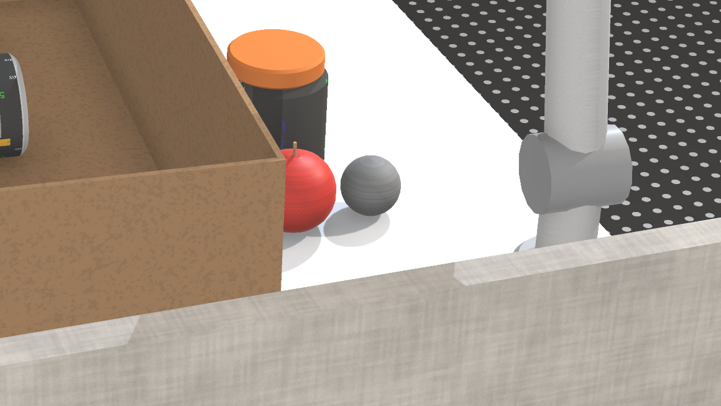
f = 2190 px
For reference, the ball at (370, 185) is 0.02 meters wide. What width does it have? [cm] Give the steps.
Real size = 2.0 cm (as stated)
No estimate is needed, so the answer is 2.0 cm.
